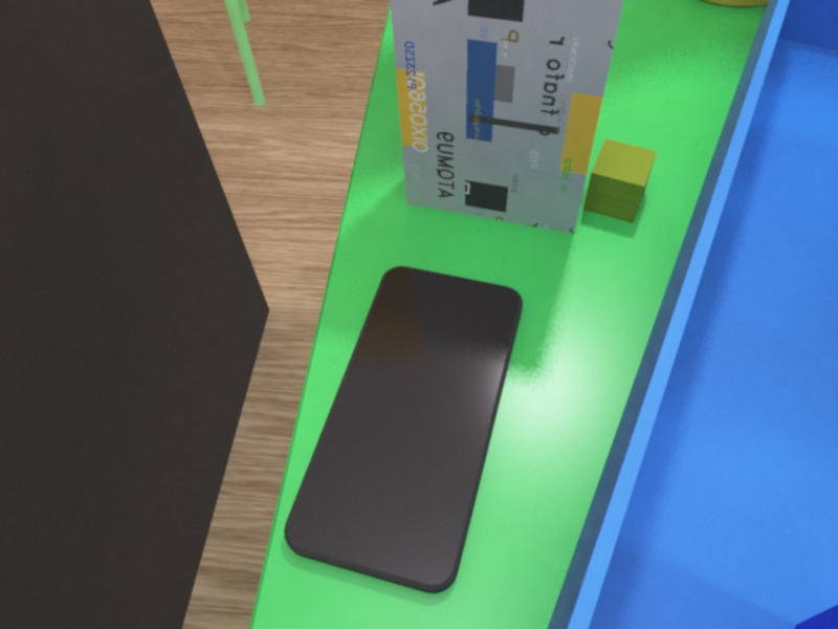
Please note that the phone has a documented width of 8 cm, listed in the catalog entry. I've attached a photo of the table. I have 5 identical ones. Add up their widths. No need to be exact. Going by the figure you gave, it's 40 cm.
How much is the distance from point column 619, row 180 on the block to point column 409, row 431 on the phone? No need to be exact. It comes to 19 cm.
